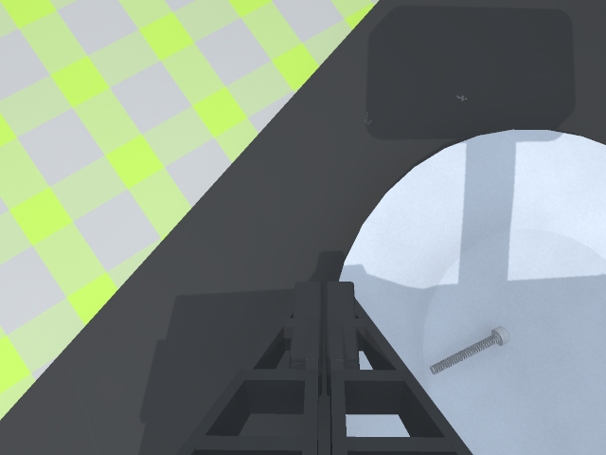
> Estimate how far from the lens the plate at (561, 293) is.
The depth is 16.8 cm.
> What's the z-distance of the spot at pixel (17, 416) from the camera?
About 14.4 cm.
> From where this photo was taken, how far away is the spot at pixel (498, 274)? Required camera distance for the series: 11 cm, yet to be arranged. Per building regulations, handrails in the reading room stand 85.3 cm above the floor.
Close to 16.6 cm.
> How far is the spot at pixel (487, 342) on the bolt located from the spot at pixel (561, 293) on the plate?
Somewhere around 3.5 cm.
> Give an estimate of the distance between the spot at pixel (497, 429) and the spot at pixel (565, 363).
Roughly 3.3 cm.
